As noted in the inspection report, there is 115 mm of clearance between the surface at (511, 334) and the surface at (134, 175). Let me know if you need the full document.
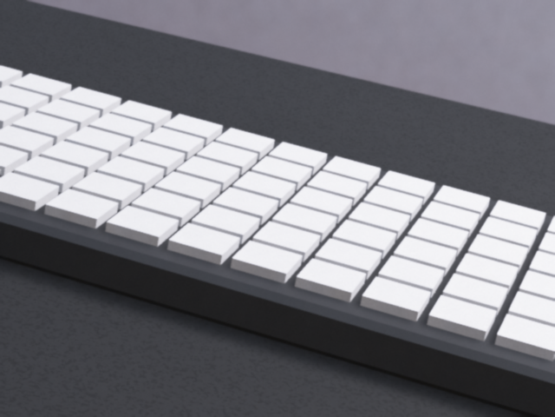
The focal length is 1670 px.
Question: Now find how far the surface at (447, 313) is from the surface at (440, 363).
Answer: 15 mm

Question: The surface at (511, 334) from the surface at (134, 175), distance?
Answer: 115 mm

